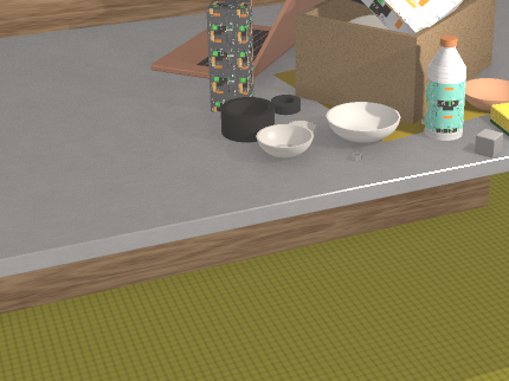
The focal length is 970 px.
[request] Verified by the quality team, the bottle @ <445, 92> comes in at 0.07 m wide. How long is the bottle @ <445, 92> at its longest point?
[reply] 0.2 m
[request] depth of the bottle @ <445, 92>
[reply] 1.8 m
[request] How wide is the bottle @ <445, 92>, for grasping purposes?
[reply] 0.07 m
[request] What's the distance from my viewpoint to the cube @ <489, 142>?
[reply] 1.76 m
